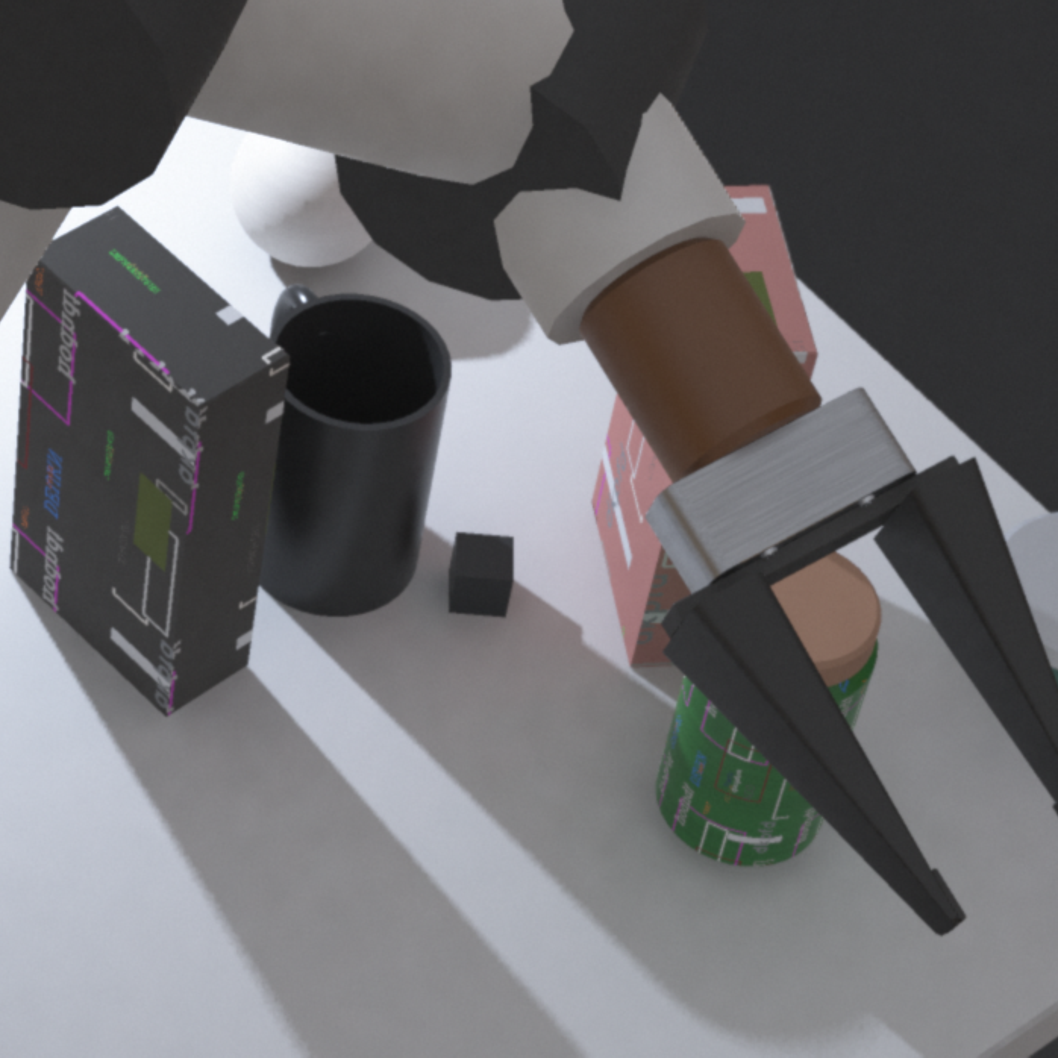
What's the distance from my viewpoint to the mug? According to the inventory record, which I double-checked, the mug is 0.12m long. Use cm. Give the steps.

Actual size = 12.0 cm (from the question)
Endpoints: (320, 614), (369, 296)
Size in the image = √((369 - 320)² + (614 - 296)²) = 322 px
Focal length ≈ 3740 px
Depth = focal length × actual size / size in the image = 3740 × 12.0 / 322 = 139.4 cm
